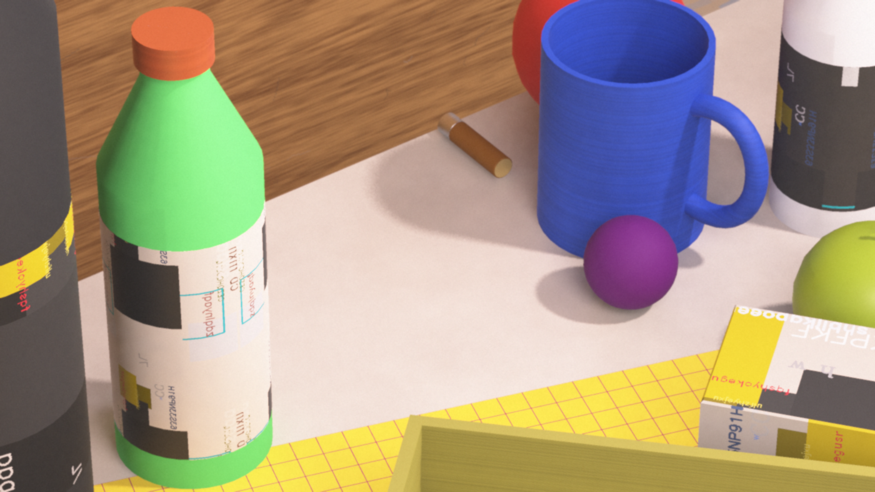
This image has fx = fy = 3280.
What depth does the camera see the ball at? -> around 1.35m
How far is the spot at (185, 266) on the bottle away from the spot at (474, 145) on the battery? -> around 0.27m
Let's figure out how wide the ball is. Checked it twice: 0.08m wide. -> 0.08m
